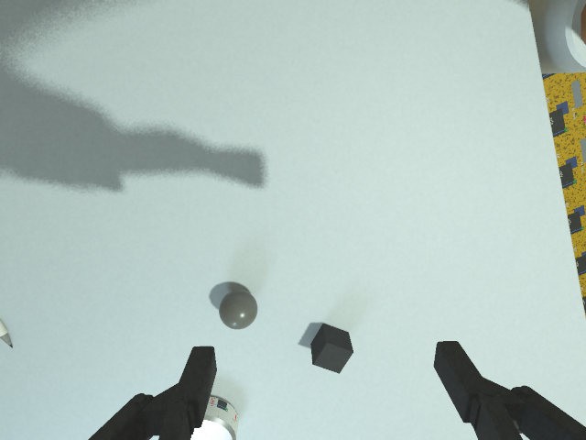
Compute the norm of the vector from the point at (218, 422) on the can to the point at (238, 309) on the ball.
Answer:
0.176 m
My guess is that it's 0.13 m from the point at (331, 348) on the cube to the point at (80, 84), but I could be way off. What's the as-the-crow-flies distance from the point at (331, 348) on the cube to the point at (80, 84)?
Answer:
0.366 m
